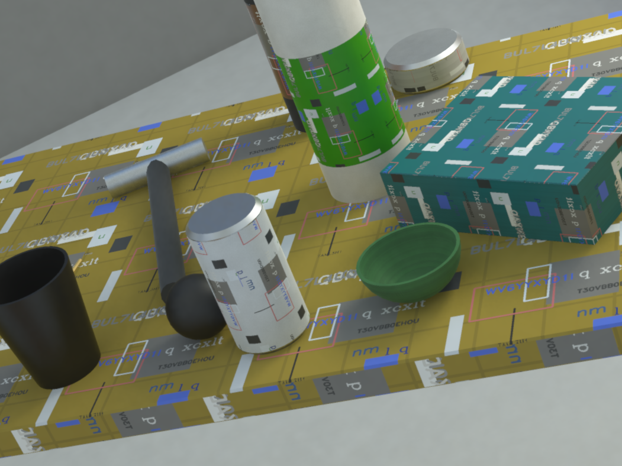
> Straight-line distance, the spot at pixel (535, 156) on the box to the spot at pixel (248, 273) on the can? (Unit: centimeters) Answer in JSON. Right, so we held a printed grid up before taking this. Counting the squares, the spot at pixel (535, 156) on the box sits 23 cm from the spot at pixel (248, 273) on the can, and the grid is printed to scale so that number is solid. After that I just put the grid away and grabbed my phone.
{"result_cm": 23}
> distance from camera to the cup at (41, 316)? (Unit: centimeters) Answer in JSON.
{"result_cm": 115}
